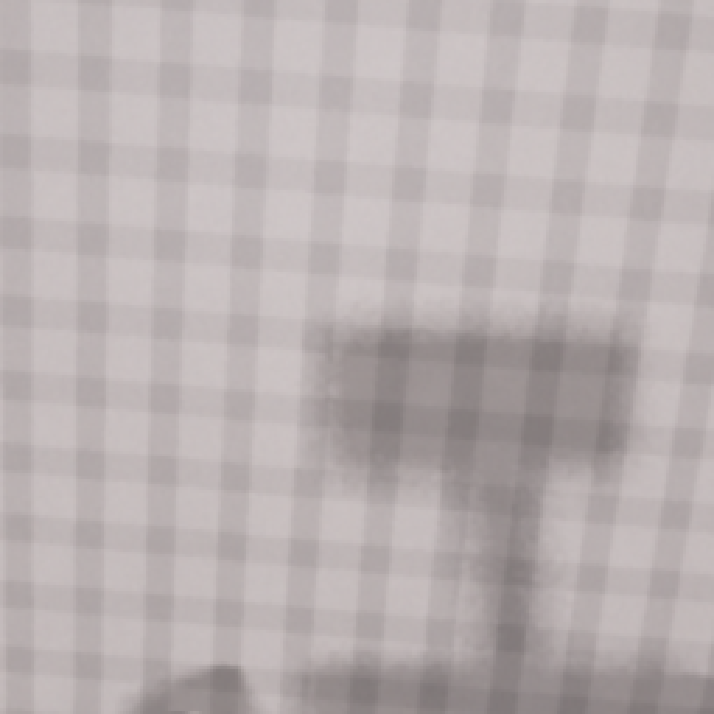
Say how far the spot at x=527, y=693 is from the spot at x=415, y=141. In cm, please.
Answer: 12 cm
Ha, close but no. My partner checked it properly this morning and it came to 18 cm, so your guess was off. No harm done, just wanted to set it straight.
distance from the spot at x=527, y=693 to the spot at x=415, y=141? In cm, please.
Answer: 18 cm
